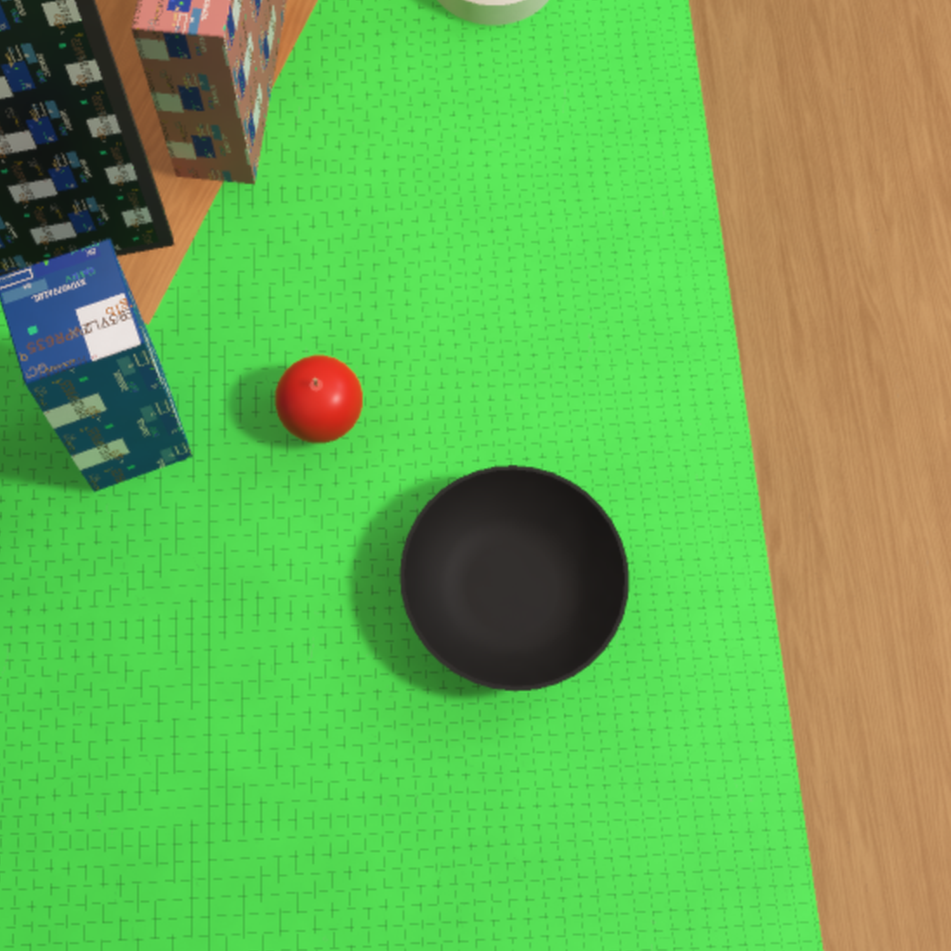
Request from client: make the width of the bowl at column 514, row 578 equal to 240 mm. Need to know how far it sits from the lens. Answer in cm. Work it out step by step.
Real size ~ 14.5 cm
Opposite edges: (434, 498), (594, 659)
Size in pixels = sqrt((594 - 434)**2 + (659 - 498)**2) = 227 px
Focal length ~ 1650 px
Distance = focal length * real size / size in pixels = 1650 * 14.5 / 227 = 105.4 cm
